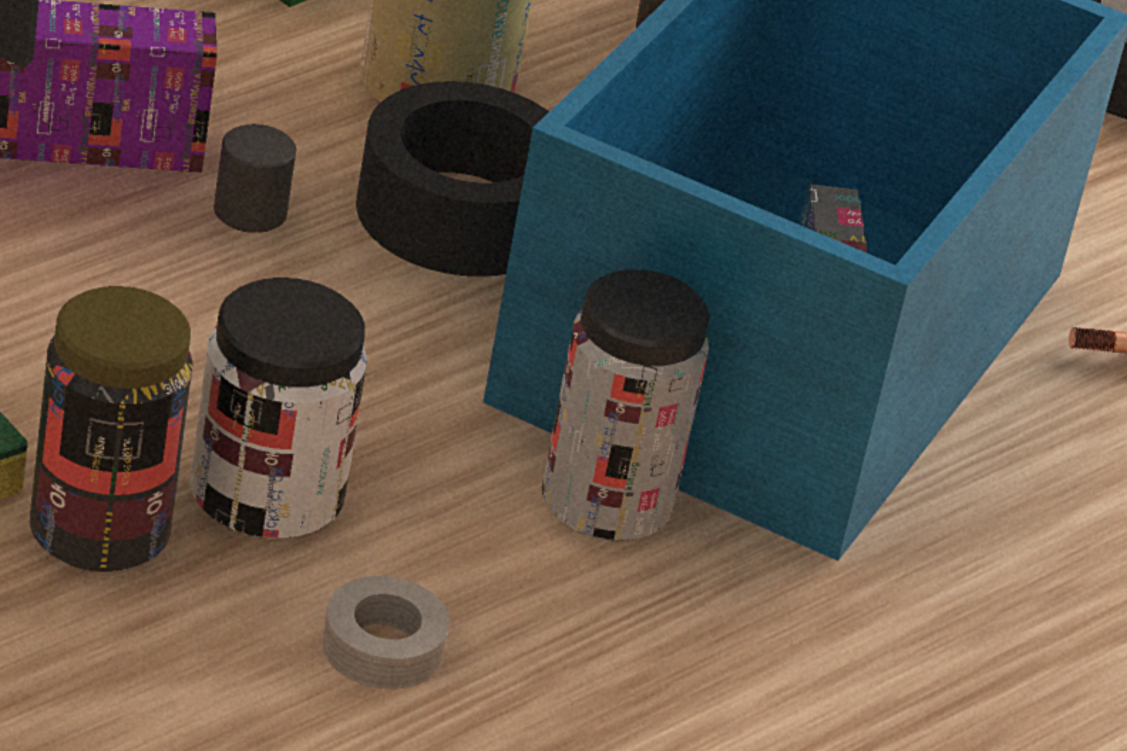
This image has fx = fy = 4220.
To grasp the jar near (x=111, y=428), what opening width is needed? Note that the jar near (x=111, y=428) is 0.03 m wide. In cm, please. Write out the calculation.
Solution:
True span = 3.0 cm (your figure)
So the width is 3.0 cm.
